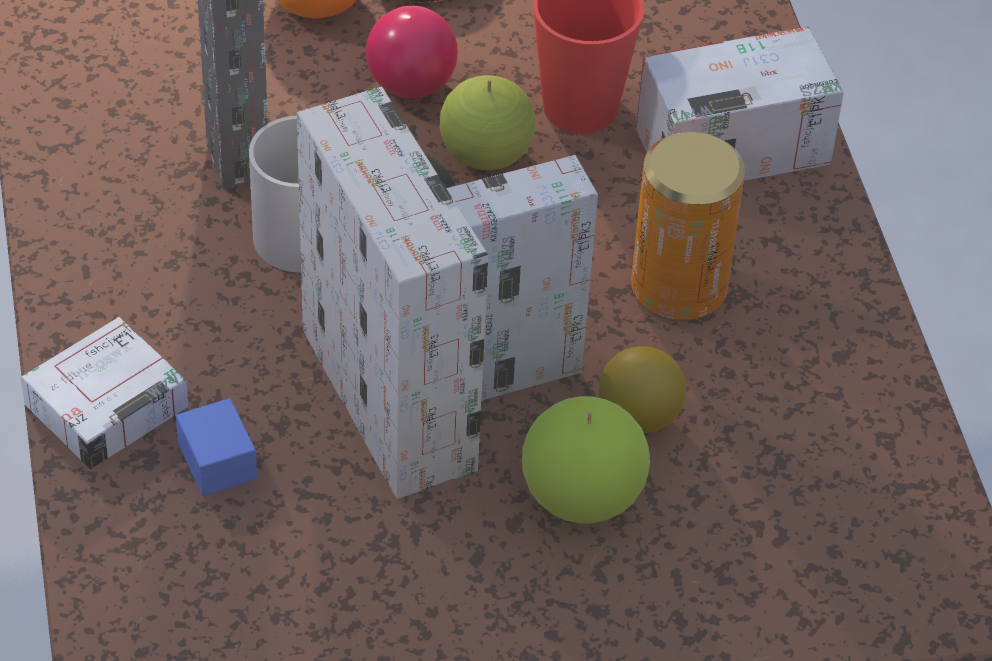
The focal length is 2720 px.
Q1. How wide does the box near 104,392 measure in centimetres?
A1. I'd put it at 9 cm.

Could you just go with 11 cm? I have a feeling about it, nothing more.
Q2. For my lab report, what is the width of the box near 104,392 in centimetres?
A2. That'd be about 9 cm.

